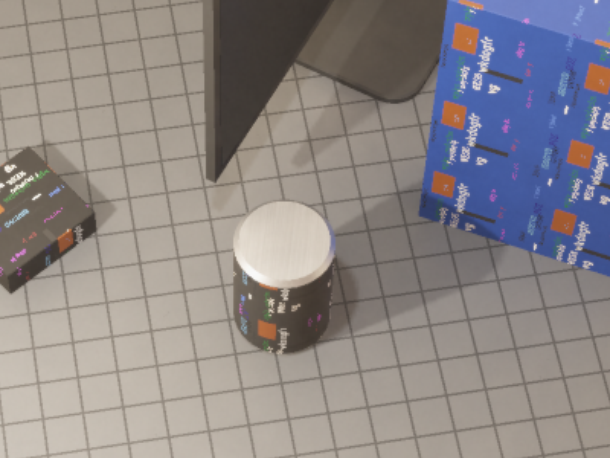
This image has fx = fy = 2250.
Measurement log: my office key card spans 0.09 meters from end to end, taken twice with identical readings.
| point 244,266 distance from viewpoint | 1.61 meters. |
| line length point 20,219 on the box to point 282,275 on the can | 0.23 meters. |
